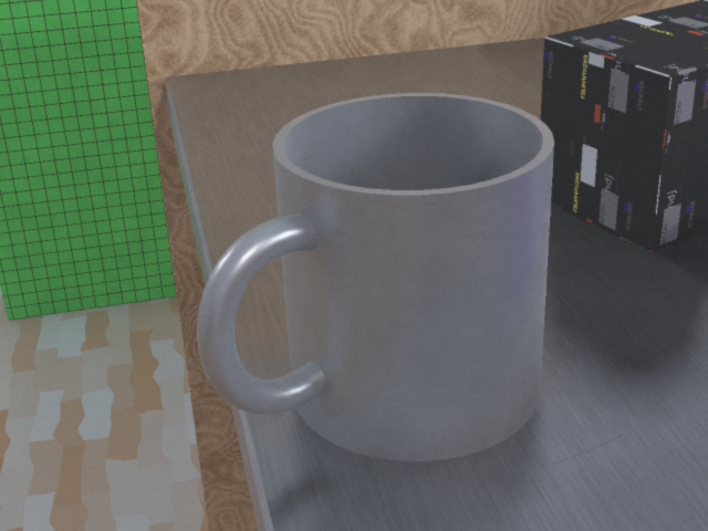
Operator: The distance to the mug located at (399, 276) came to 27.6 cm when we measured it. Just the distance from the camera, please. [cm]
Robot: Based on your figure, 27.6 centimetres.
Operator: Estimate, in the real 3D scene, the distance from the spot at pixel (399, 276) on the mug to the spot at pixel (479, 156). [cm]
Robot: I get 7.5 centimetres.
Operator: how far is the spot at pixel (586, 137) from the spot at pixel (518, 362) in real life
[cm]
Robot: It comes to 15.5 centimetres.
